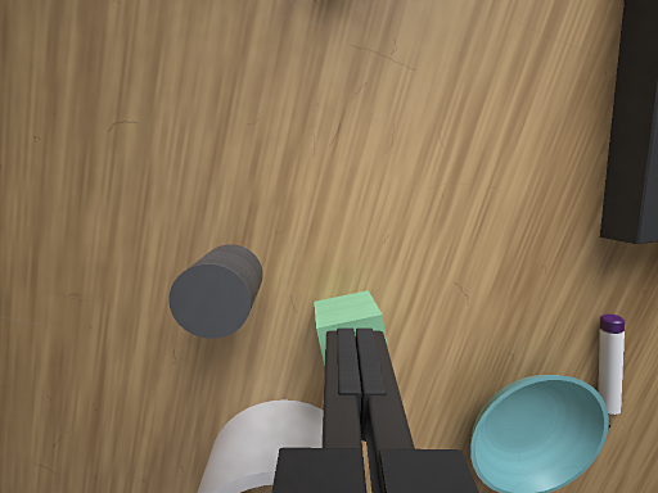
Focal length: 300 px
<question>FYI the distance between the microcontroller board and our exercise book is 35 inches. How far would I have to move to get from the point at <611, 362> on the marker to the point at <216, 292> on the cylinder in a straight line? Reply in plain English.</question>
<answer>9.7 inches or so.</answer>
